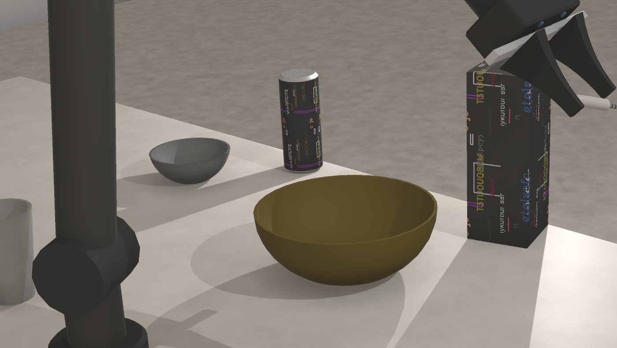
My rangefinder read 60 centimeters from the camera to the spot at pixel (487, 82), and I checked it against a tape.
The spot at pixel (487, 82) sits 60 centimeters from the camera.
